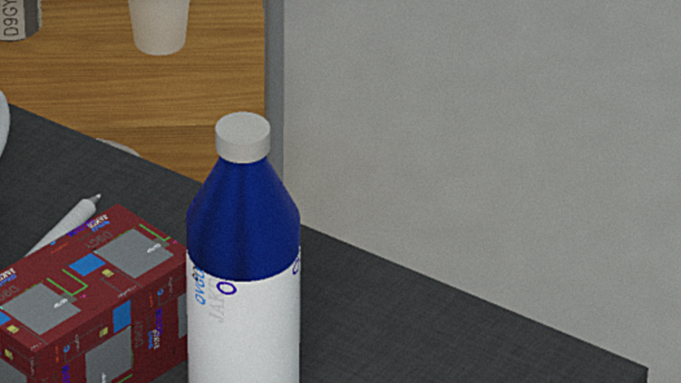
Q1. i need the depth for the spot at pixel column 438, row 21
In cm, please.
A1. 382

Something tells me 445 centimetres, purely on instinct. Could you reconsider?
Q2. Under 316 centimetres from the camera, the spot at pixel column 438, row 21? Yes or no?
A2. No

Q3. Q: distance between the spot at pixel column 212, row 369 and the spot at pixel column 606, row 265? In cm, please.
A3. 160

